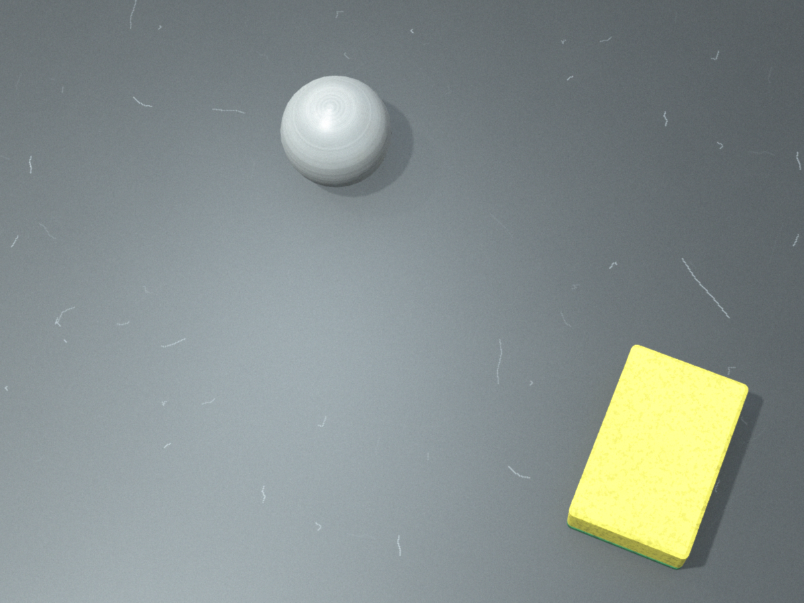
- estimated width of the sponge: 6.8 cm
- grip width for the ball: 6.5 cm
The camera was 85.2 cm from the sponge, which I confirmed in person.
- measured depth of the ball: 90.1 cm
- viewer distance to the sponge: 85.2 cm
